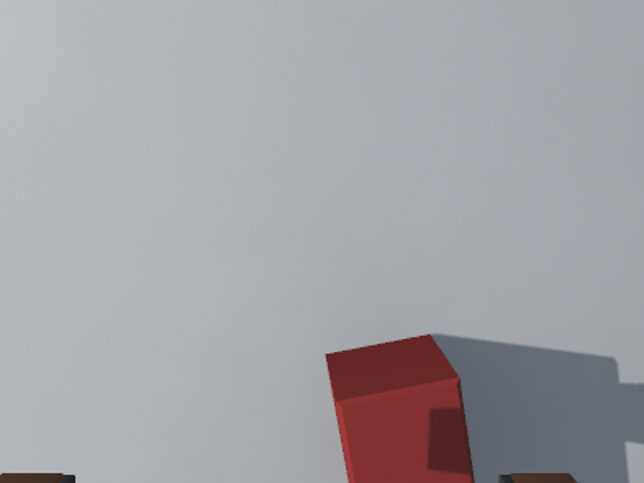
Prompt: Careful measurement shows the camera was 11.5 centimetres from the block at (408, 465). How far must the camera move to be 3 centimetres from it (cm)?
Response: 8.5 centimetres

